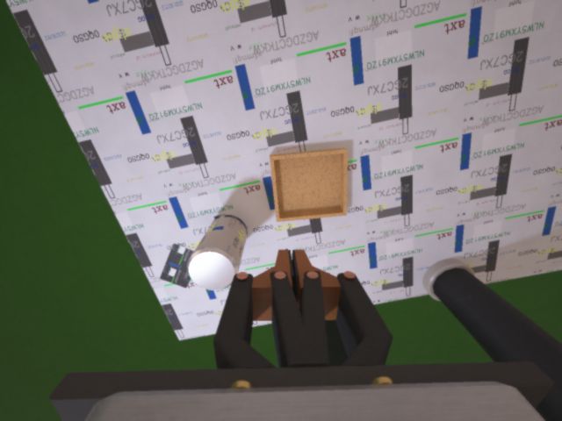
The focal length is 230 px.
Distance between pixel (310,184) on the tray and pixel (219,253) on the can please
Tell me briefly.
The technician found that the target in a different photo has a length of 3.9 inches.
Just about 7.3 inches.

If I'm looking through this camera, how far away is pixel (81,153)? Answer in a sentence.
It's 48.6 inches away.

